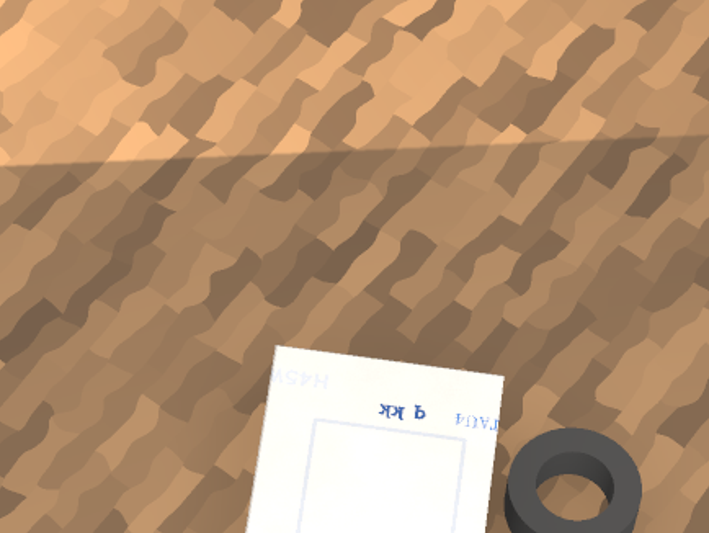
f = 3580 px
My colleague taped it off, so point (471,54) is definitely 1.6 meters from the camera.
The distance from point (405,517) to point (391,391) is 0.06 meters.
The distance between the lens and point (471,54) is 1.6 meters.
